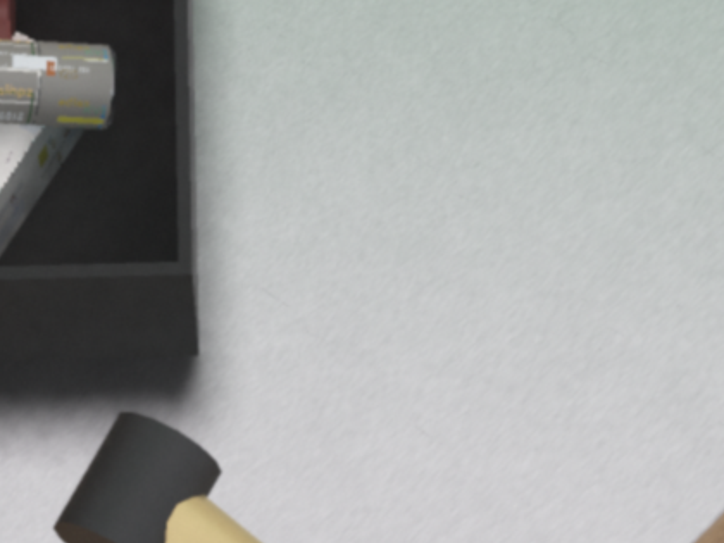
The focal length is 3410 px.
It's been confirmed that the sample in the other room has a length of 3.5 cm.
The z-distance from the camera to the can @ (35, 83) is 266 cm.
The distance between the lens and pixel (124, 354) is 274 cm.
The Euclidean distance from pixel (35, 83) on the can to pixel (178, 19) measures 12 cm.
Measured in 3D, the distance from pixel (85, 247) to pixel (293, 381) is 21 cm.
